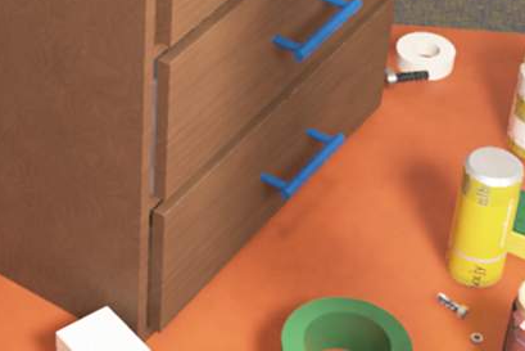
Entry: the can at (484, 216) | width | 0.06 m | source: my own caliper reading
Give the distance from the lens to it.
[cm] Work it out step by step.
Physical size = 6.0 cm (as stated)
Edges: (455, 211), (512, 222)
Size in pixels = sqrt((512 - 455)^2 + (222 - 211)^2) = 58 px
Focal length: about 1520 px
Depth = focal length * physical size / size in pixels = 1520 * 6.0 / 58 = 157.2 cm
